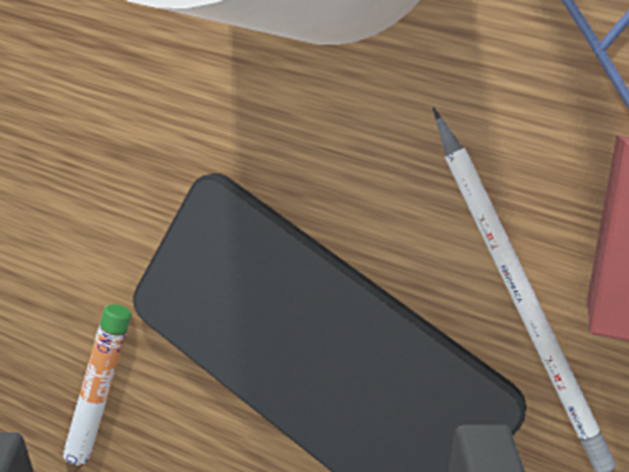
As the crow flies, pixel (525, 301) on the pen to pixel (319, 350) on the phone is 8 cm.
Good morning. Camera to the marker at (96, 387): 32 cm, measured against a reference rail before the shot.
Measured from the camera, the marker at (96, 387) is 32 cm away.
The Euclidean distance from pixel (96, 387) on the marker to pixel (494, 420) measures 18 cm.
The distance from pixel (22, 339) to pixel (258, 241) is 15 cm.
